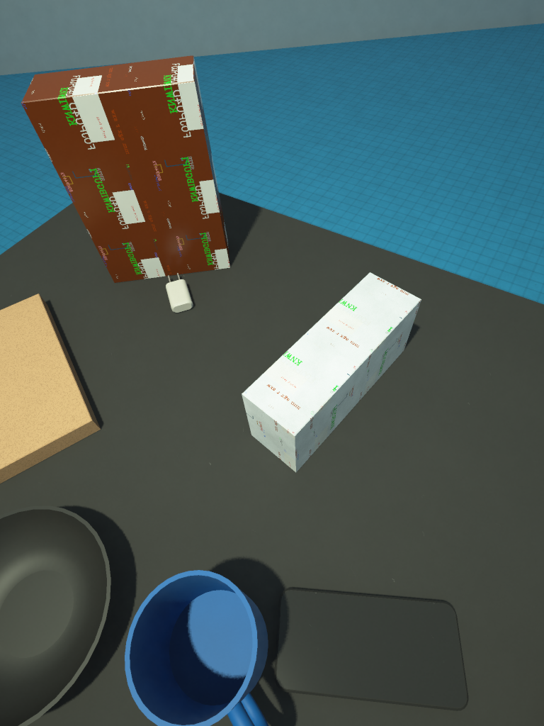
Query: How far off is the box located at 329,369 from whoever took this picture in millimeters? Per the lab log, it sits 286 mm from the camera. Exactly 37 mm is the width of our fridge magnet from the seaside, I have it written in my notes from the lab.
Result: 286 mm
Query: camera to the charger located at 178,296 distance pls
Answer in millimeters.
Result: approx. 411 mm
